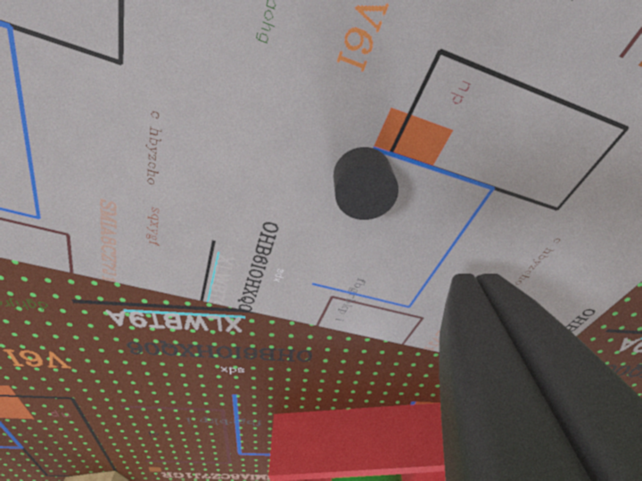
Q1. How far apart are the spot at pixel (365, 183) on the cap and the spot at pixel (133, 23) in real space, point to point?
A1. about 7.2 centimeters

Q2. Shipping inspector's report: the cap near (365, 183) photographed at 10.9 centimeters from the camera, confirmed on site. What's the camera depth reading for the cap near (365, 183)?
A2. 10.9 centimeters

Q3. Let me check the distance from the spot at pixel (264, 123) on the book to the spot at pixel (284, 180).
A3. about 2.1 centimeters

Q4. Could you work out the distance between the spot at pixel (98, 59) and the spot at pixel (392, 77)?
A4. about 8.4 centimeters

